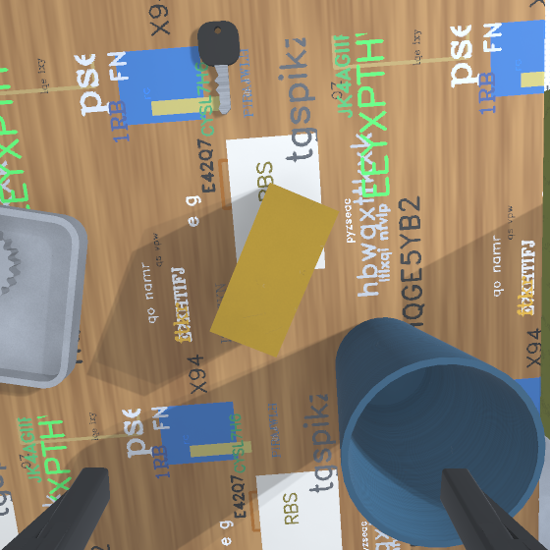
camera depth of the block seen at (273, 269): 10 inches
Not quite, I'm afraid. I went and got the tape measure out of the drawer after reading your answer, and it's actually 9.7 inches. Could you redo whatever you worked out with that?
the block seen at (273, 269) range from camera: 9.7 inches
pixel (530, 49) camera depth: 11.2 inches
